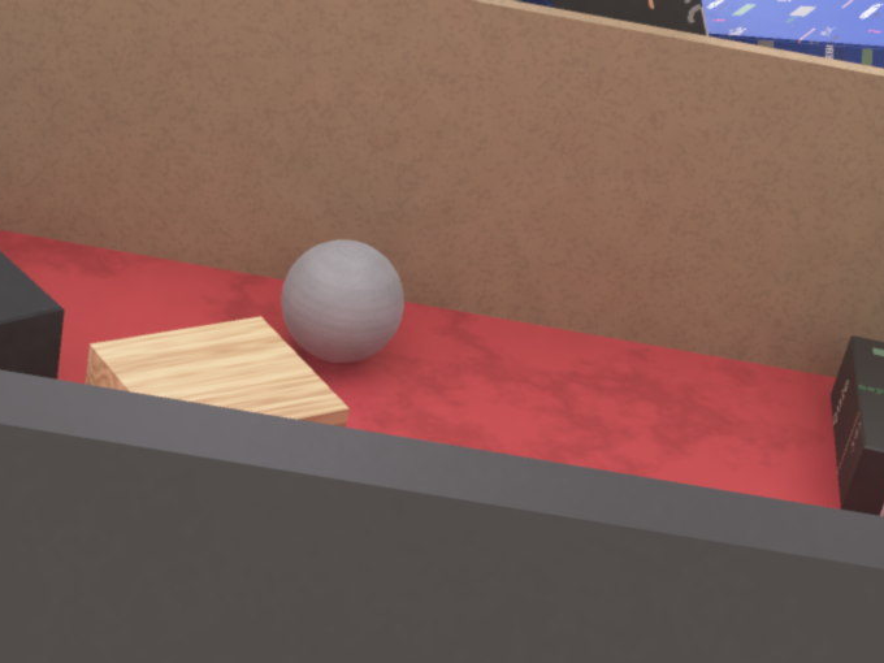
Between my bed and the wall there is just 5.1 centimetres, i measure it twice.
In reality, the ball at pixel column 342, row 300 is 4.2 centimetres wide.
